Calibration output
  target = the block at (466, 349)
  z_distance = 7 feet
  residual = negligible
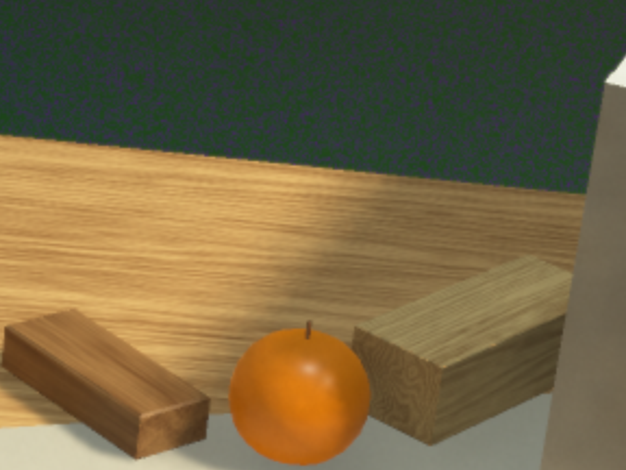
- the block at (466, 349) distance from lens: 7 feet
